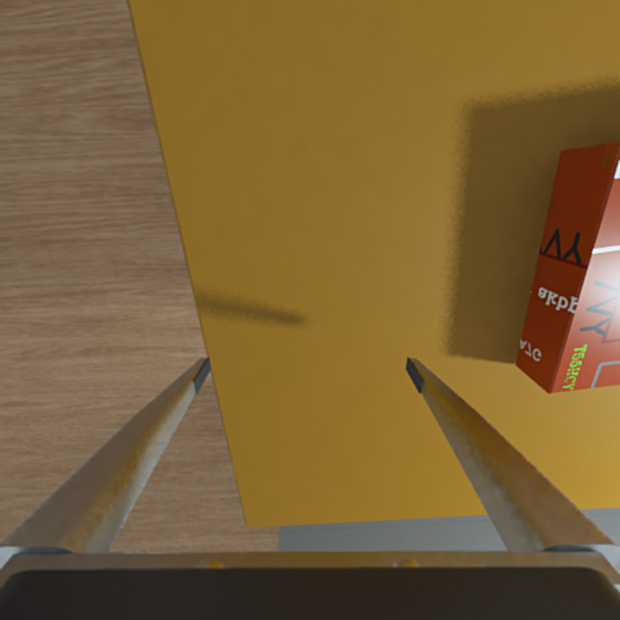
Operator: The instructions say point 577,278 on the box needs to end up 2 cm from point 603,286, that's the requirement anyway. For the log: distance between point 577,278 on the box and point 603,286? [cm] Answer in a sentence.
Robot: The direct distance between point 577,278 on the box and point 603,286 works out to 1.1 centimetres.
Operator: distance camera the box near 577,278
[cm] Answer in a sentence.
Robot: The range from the camera to the box near 577,278 is 11.5 centimetres.
